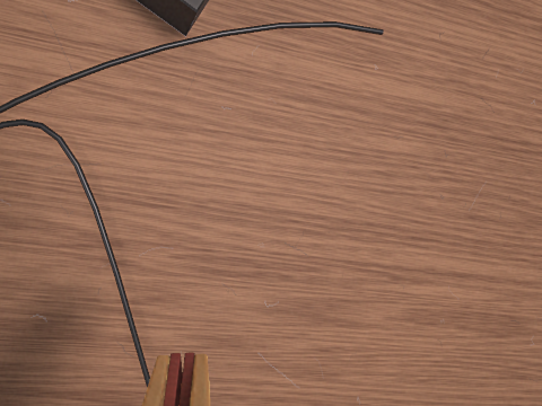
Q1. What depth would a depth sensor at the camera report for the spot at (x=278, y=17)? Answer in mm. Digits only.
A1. 238

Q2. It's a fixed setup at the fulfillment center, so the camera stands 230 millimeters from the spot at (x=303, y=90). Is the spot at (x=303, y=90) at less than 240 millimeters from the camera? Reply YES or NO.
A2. YES.

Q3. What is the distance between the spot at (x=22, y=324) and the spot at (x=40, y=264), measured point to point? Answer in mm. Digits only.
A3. 28

